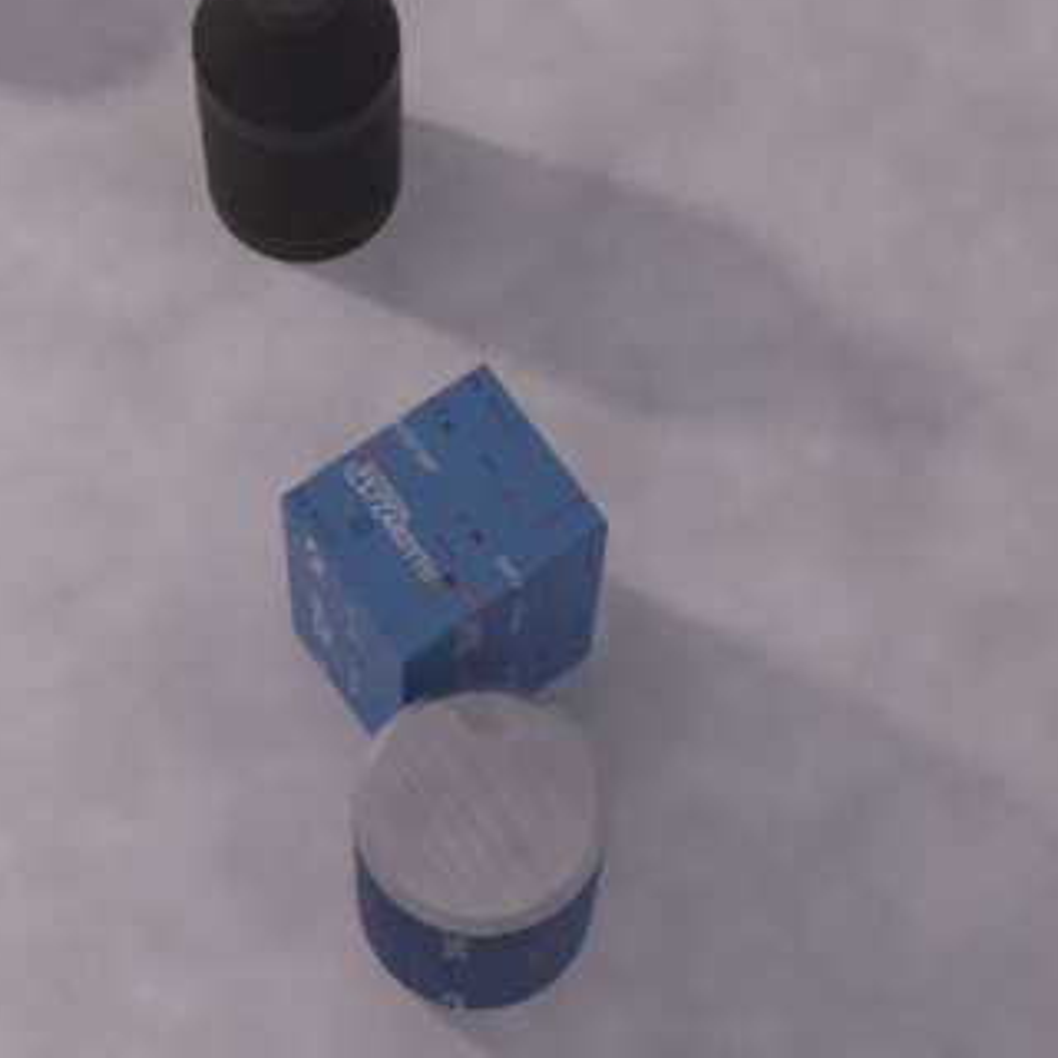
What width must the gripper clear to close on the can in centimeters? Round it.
7
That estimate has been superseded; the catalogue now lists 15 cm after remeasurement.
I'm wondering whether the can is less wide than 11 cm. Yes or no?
No.
